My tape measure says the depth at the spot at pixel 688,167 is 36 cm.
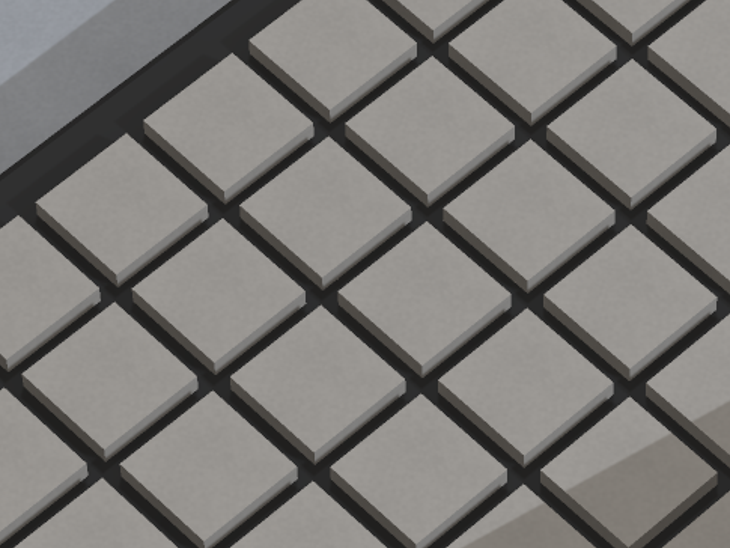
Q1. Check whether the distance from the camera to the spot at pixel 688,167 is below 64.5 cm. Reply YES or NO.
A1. YES

